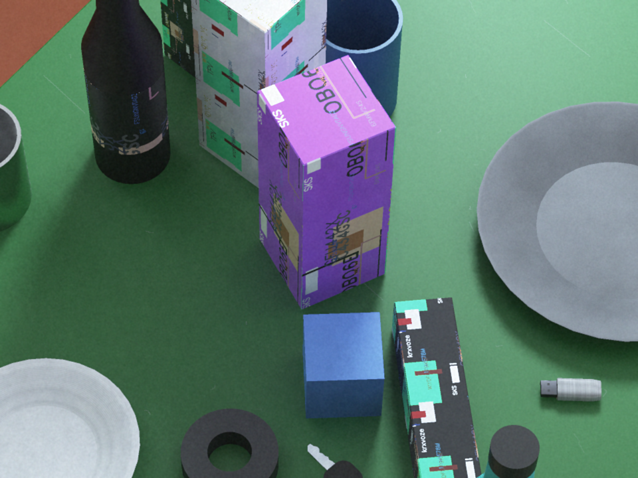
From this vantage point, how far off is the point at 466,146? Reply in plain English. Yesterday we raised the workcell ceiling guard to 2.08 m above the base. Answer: It's roughly 1.69 m from the lens.
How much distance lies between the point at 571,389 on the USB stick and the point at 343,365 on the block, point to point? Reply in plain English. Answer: It comes to 0.18 m.
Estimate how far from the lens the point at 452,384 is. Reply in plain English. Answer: 1.53 m or so.
